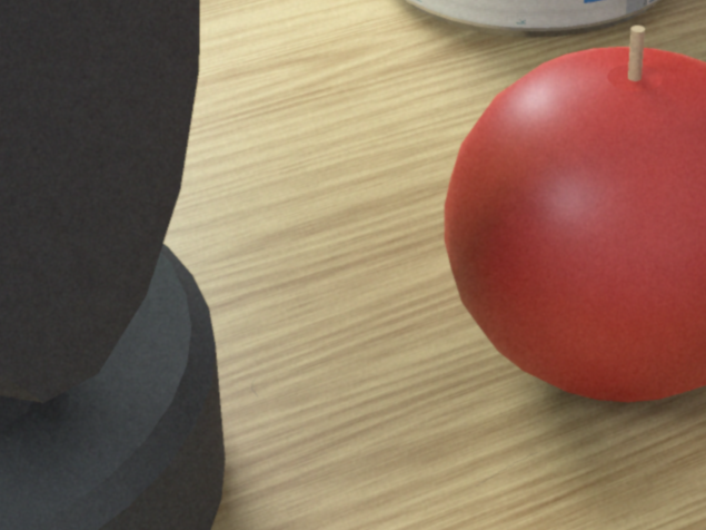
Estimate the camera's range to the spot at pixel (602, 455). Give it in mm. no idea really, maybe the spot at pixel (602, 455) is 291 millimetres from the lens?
363
